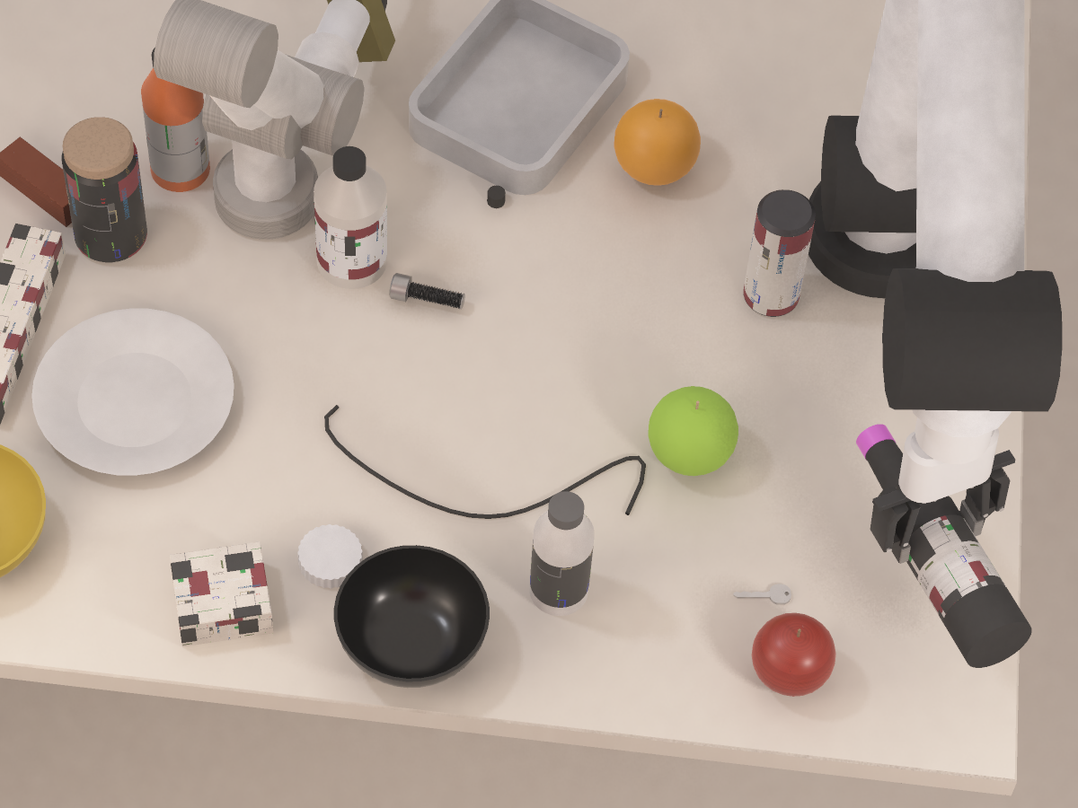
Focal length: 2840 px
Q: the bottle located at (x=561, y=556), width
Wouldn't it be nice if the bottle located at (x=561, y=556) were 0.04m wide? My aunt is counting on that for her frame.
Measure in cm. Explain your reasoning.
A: Depth: about 240.6 cm
Edges: (531, 550), (591, 556)
Size in pixels = sqrt((591 - 531)^2 + (556 - 550)^2) = 60 px
Real size = depth * size in pixels / focal length = 240.6 * 60 / 2840 = 5.1 cm
